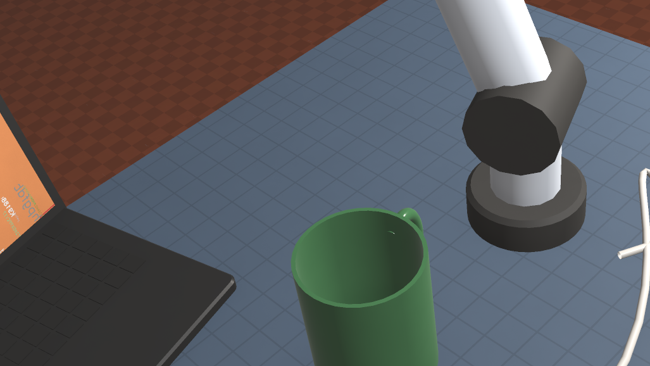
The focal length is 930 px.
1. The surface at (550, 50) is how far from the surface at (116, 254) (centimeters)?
39.1
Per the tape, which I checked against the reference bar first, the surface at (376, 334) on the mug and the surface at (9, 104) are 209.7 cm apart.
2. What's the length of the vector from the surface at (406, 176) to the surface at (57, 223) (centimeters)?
31.5
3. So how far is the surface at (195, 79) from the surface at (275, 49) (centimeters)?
23.1
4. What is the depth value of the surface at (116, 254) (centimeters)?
78.8
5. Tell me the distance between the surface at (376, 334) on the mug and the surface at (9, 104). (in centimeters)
209.7
